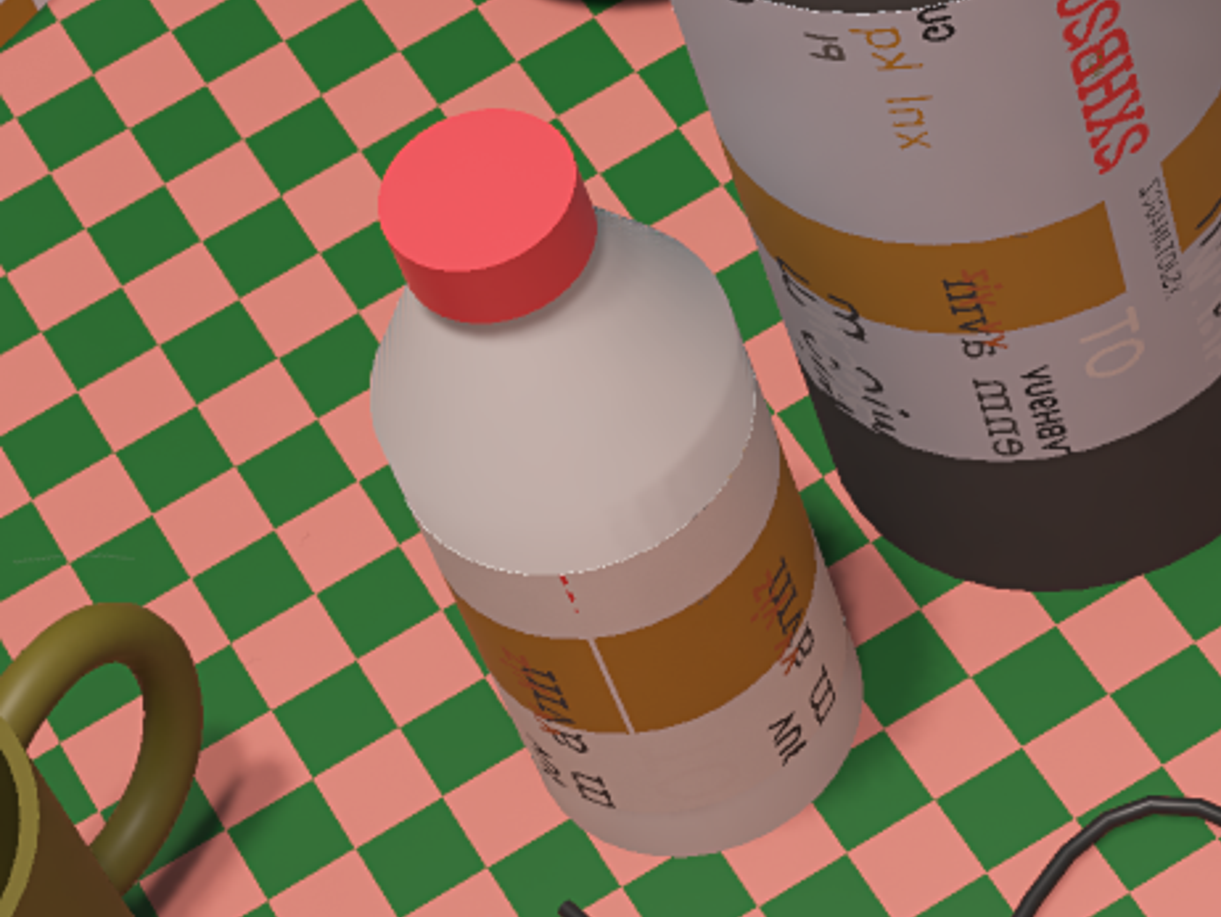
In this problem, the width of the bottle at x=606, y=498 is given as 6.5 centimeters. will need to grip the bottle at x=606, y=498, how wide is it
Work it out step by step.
Physical span ~ 6.5 cm (your figure)
No estimate is needed, so the answer is 6.5 cm.
